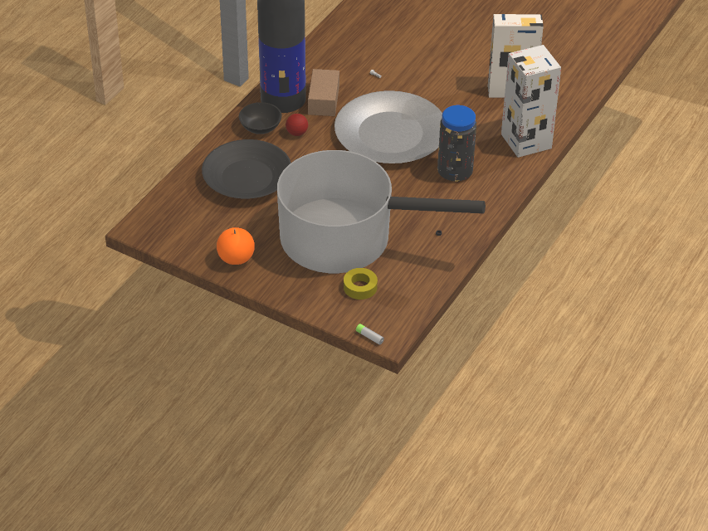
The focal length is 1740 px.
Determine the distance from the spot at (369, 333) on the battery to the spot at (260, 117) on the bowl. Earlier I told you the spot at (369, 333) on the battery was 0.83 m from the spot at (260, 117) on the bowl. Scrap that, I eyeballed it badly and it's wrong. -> about 0.61 m
